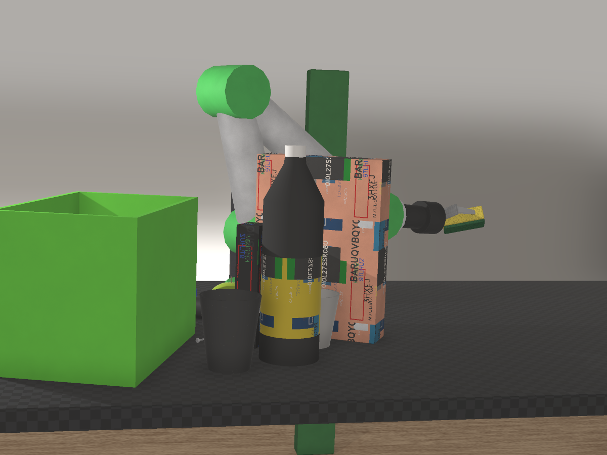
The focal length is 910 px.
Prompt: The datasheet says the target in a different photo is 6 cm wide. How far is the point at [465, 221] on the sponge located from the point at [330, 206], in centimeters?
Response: Straight line: 66.2 centimetres.

